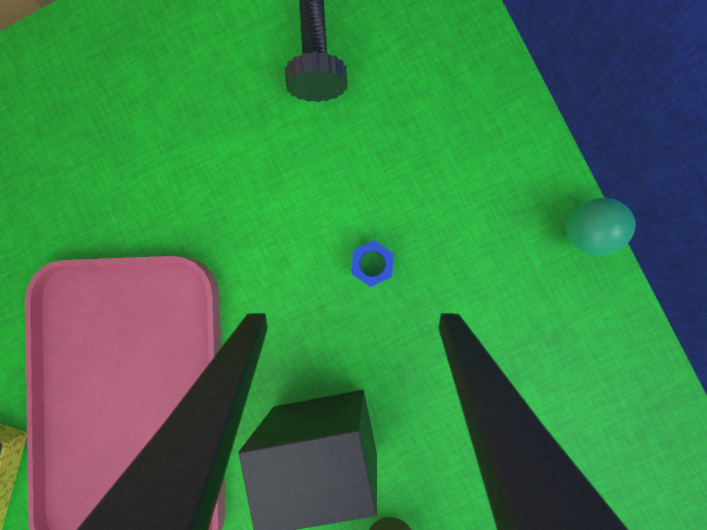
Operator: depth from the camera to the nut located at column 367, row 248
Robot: The nut located at column 367, row 248 sits about 291 mm away.
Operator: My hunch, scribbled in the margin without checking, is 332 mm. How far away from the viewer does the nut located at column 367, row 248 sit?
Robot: 291 mm.
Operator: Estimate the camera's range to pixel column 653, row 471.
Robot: Maybe 290 mm.
